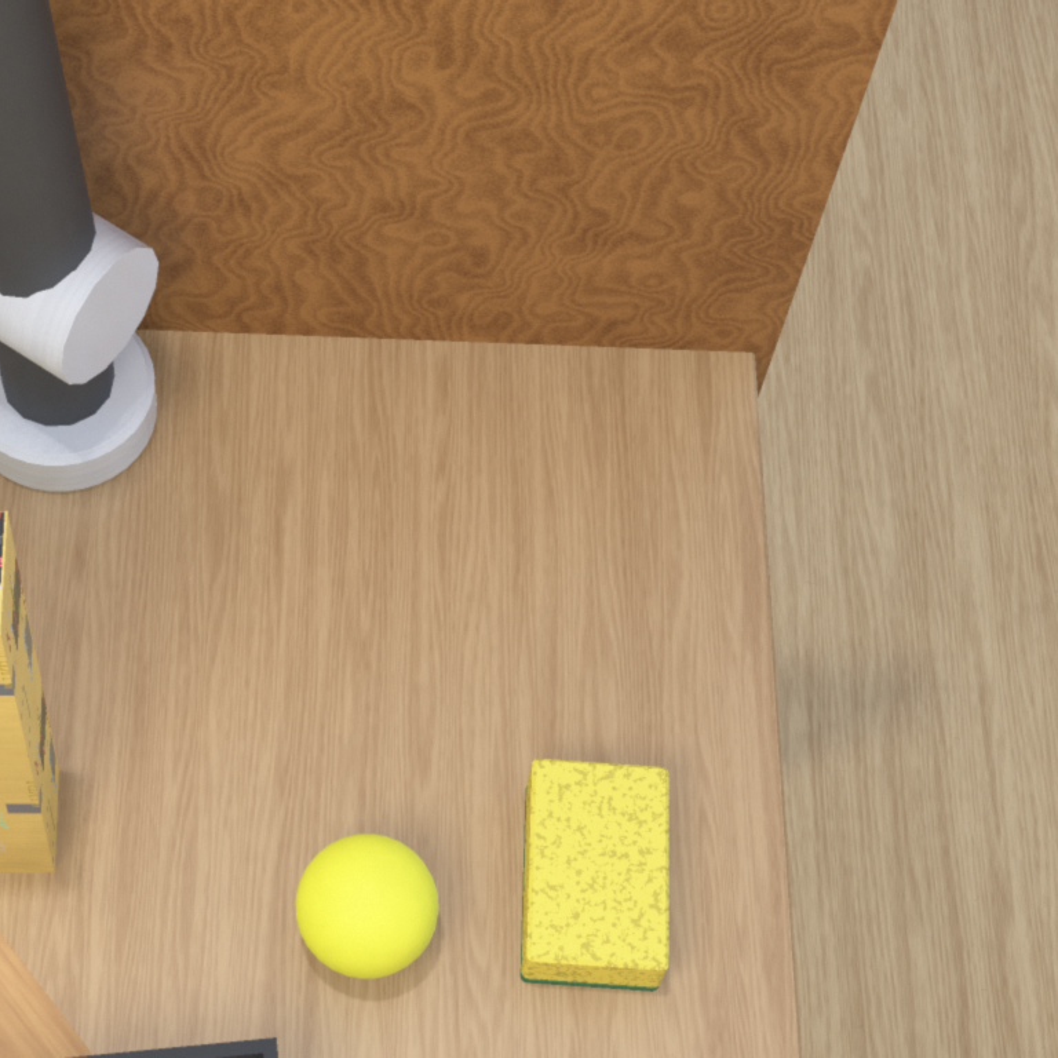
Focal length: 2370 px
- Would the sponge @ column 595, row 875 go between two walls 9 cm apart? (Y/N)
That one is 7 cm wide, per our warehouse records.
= Y
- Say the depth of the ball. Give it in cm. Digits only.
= 110
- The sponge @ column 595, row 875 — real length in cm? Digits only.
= 11
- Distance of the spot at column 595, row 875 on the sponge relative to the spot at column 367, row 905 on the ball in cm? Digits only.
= 12
